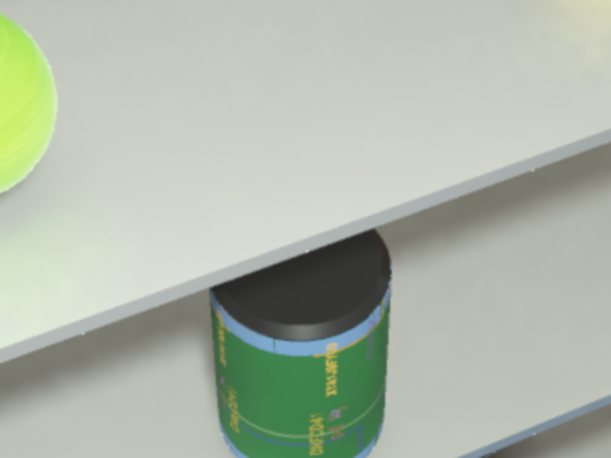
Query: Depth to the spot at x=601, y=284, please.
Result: about 85.1 centimeters
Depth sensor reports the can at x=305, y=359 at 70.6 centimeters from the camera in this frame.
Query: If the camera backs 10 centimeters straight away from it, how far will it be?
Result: 80.6 centimeters
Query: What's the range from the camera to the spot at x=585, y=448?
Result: about 101.1 centimeters
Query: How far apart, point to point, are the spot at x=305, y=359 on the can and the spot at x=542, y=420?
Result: about 14.6 centimeters
